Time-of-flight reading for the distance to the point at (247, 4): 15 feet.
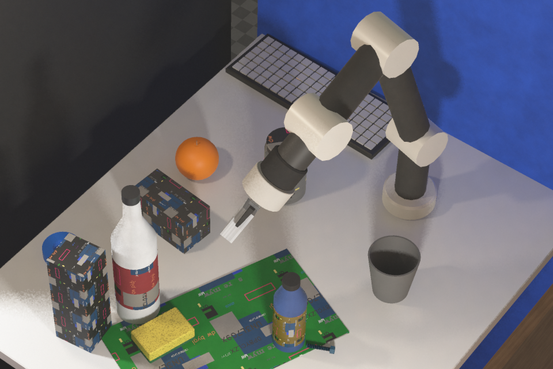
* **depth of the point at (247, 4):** 15 feet
